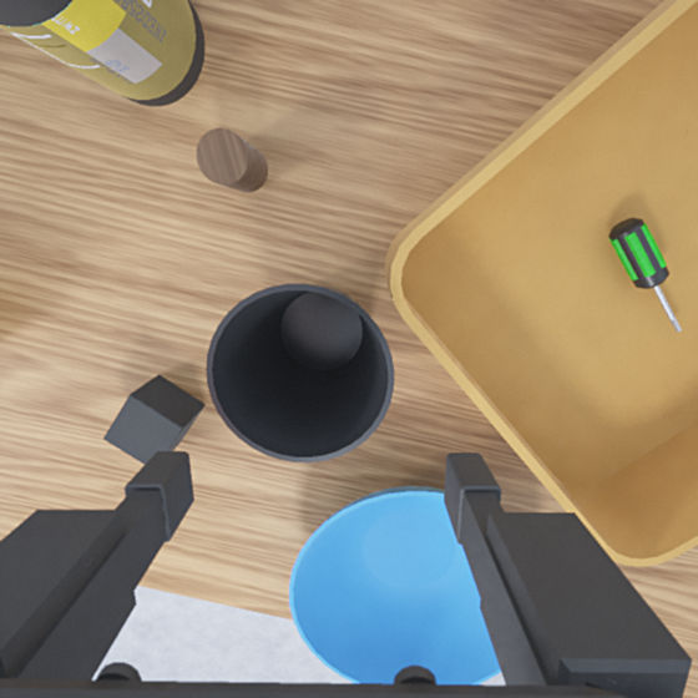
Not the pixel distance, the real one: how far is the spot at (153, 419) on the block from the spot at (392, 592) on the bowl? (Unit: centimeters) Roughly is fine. around 24 cm
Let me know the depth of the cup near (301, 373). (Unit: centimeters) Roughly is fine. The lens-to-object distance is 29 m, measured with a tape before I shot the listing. That 29 m doesn't fit this picture. I'd estimate 29 cm.
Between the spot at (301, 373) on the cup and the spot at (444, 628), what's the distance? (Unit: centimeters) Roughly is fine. around 24 cm
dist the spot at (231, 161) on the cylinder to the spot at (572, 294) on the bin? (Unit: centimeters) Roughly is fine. around 23 cm
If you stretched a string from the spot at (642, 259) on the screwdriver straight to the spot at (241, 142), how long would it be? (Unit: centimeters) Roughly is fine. around 24 cm
